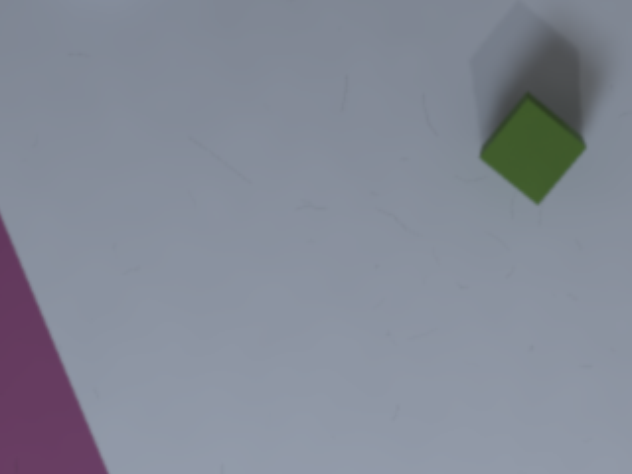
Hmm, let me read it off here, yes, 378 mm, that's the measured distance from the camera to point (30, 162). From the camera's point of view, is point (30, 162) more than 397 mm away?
no

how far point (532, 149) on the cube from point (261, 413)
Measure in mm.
129 mm

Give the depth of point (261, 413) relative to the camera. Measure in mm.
384 mm

